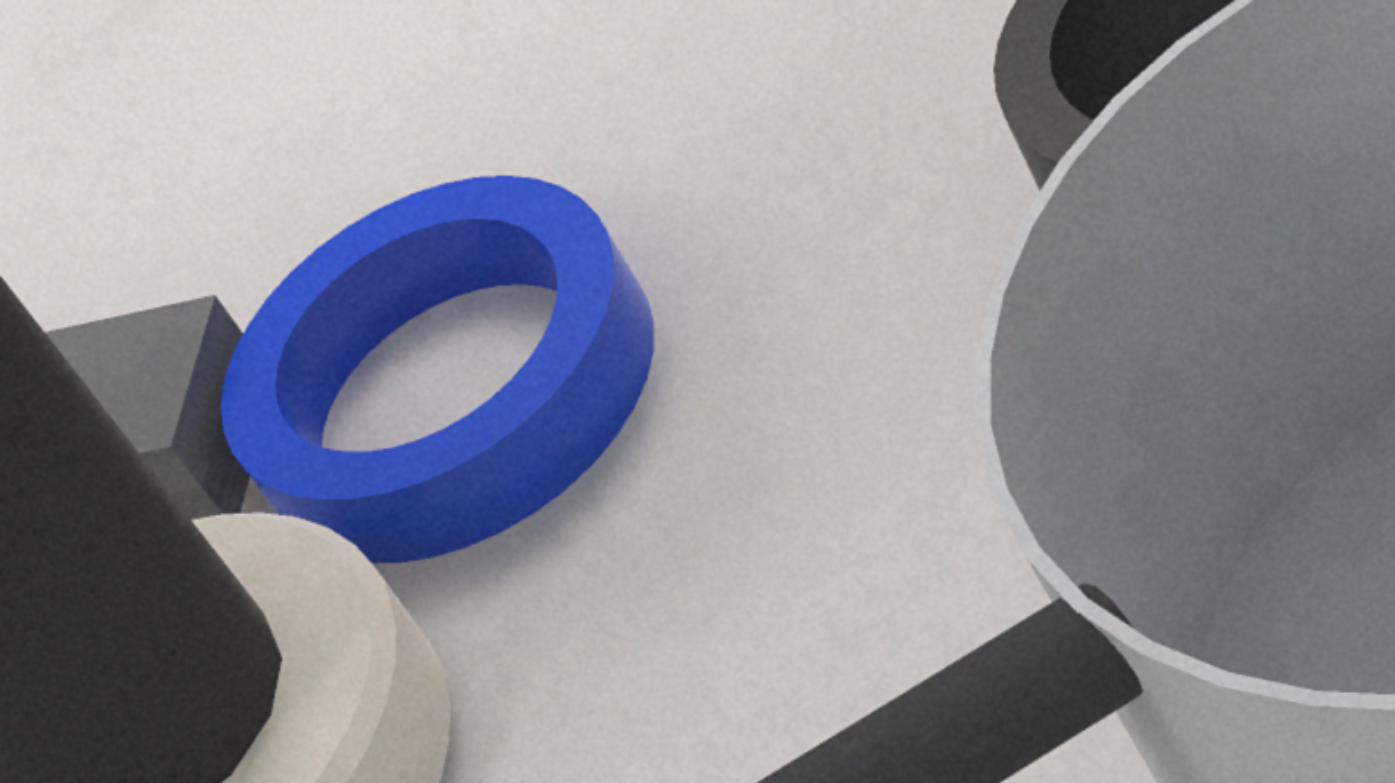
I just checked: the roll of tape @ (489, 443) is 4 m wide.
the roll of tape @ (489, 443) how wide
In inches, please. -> I think there's been a mix-up: it looks like 4 inches, not 4 m.
